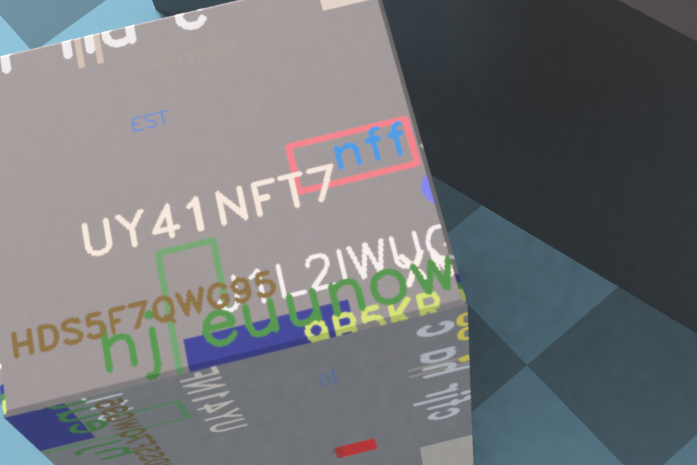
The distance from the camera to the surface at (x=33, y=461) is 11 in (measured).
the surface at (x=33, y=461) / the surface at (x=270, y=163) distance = 5 in
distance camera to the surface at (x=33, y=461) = 11 in
